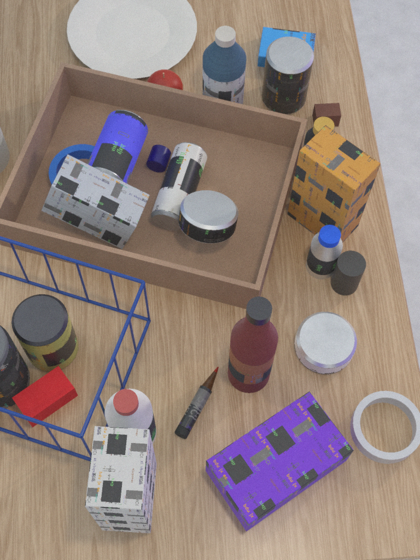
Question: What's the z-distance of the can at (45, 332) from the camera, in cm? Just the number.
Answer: 106.1

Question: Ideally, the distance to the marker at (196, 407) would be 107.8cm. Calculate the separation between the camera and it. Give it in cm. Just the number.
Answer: 111.5

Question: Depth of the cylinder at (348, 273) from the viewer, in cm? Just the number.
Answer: 115.1

